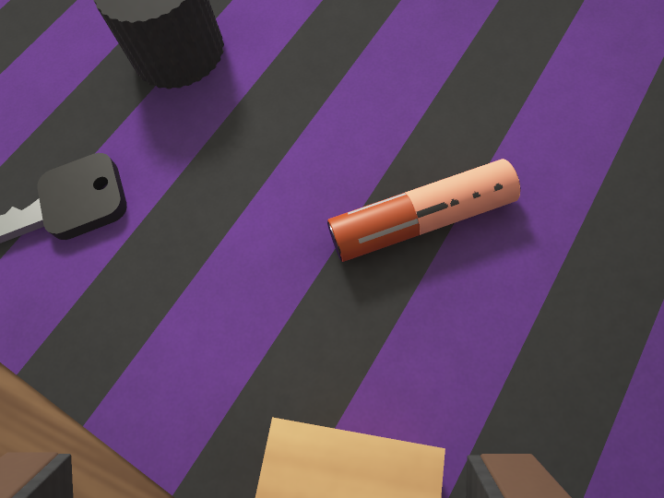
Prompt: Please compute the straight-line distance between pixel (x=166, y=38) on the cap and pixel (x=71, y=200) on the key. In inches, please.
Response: 2 in.

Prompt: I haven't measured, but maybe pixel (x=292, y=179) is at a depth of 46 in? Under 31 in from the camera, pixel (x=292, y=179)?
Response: Yep.

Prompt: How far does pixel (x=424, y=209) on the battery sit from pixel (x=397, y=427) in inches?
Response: 2 in.

